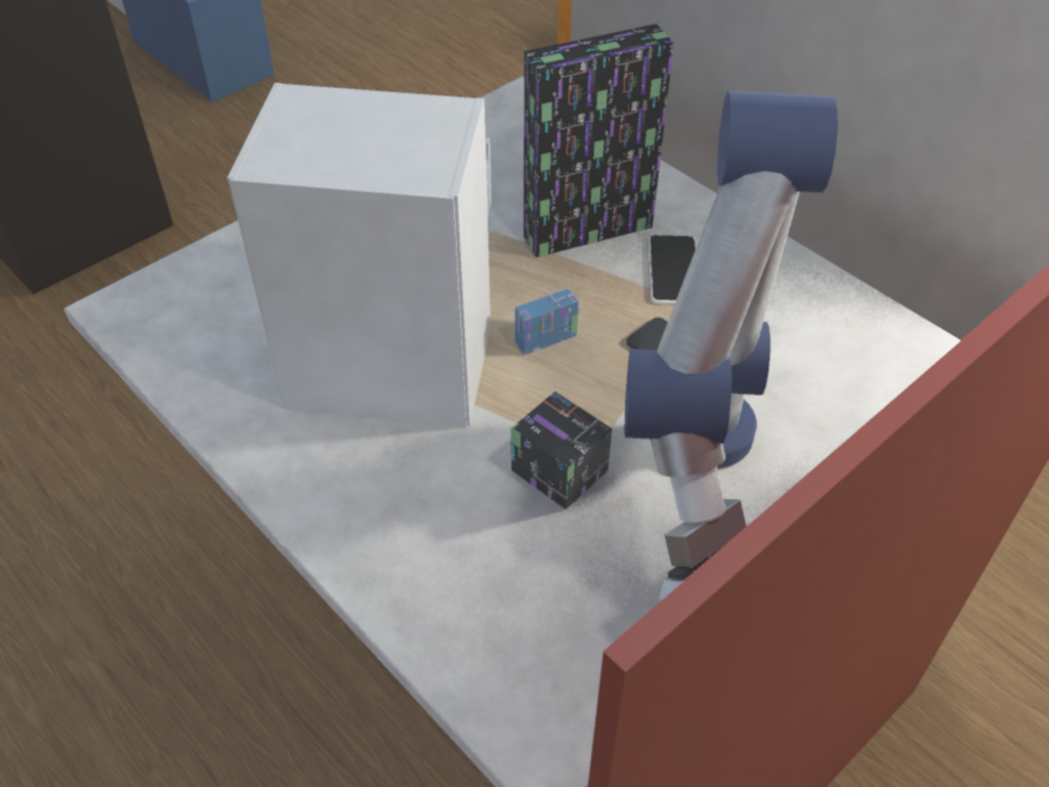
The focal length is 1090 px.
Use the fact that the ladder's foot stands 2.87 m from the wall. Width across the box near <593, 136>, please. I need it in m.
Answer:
roughly 0.2 m
